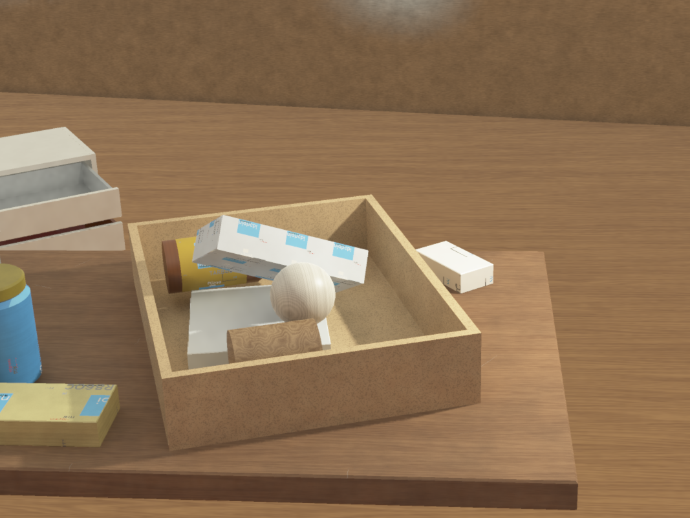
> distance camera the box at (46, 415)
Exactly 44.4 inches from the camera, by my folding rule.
44.4 inches
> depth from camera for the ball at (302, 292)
47.8 inches
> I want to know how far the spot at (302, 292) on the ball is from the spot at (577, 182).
119.1 inches
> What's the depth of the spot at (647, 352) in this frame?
117.1 inches
